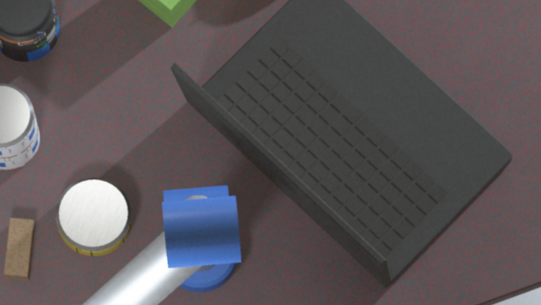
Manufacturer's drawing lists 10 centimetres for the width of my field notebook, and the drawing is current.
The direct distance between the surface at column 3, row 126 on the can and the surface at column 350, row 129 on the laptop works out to 40 centimetres.
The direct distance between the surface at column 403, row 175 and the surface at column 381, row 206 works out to 4 centimetres.
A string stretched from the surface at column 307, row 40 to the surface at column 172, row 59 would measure 16 centimetres.
